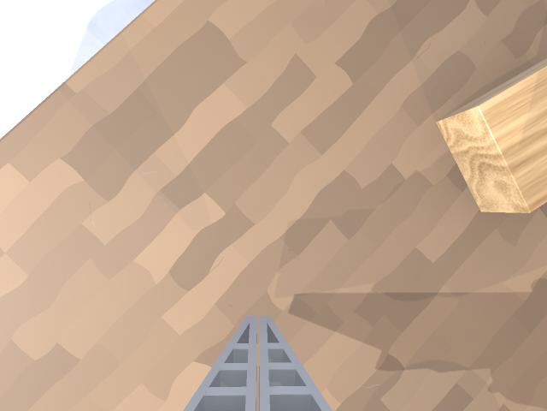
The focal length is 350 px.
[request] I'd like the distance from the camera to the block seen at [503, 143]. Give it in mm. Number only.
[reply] 167
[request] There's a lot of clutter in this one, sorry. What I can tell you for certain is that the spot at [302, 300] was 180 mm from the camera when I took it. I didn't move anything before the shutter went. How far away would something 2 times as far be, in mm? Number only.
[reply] 360
